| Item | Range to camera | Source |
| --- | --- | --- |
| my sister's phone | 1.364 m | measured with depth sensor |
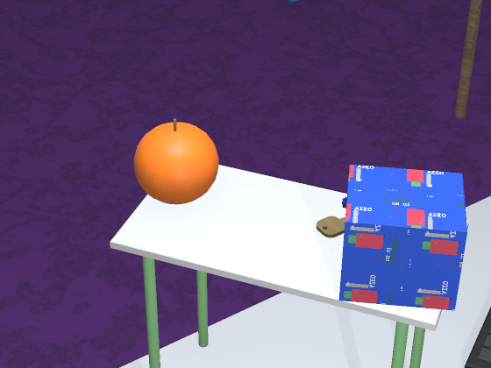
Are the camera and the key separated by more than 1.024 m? No.
